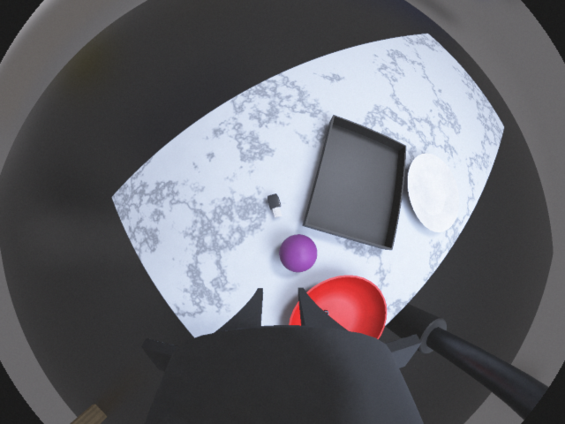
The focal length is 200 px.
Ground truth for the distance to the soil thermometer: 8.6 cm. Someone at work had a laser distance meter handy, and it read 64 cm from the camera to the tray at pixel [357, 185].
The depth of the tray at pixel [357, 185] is 64 cm.
